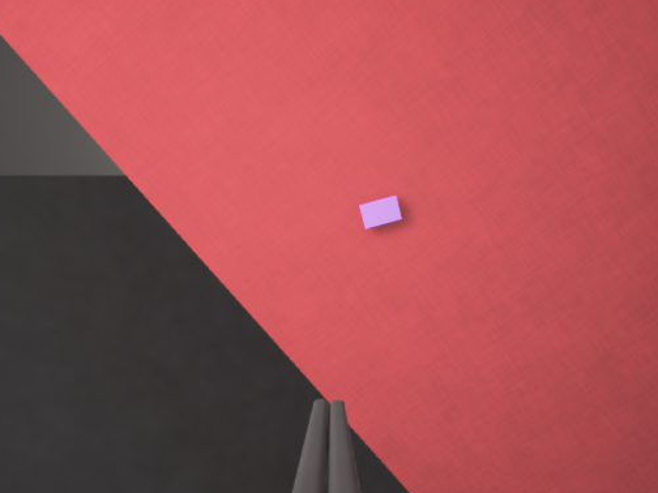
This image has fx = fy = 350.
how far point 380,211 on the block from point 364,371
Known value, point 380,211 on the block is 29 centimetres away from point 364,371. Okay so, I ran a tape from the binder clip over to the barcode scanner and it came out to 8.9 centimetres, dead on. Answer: 29 centimetres
